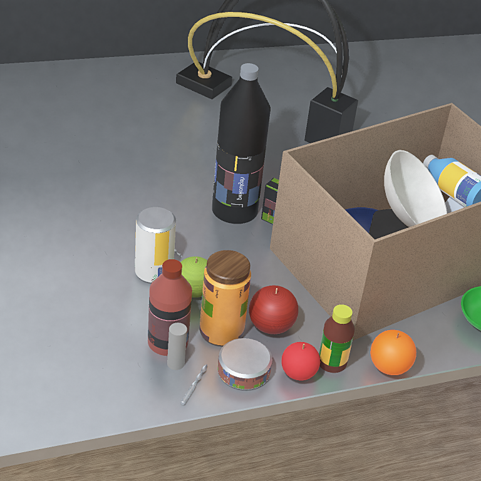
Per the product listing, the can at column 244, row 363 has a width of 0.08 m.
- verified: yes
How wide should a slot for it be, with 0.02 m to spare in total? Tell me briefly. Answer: It works out to 0.1 m.
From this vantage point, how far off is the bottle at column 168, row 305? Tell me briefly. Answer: It's 1.5 m away.
